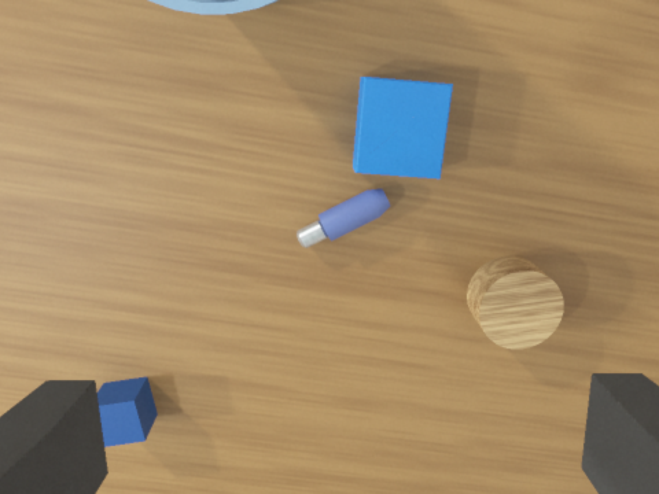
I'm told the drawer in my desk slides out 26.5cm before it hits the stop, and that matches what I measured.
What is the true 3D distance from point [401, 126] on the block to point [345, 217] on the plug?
4.9cm

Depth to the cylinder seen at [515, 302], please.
27cm

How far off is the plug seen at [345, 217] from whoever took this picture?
26.4cm

